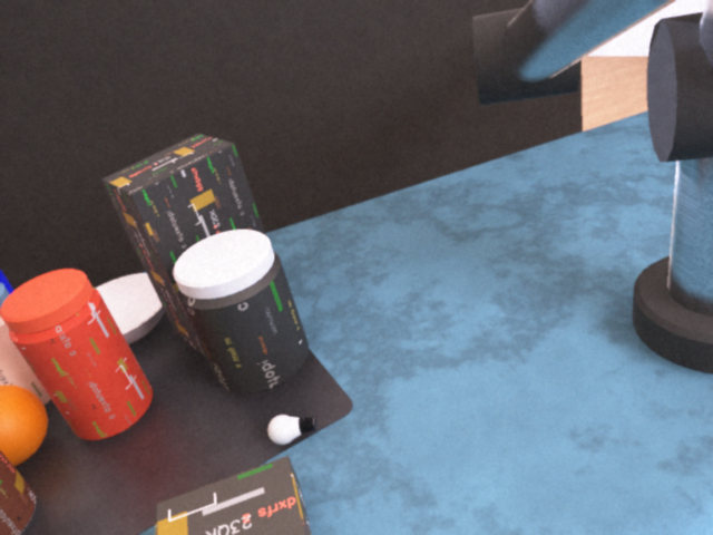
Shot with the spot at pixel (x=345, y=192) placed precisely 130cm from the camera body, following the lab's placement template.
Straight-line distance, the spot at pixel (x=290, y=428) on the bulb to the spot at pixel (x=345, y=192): 77.1cm.
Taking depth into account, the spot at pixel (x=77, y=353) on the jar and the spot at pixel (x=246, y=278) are 18.2cm apart.
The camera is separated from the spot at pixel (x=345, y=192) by 130cm.
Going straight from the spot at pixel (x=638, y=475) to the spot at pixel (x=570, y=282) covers 27cm.
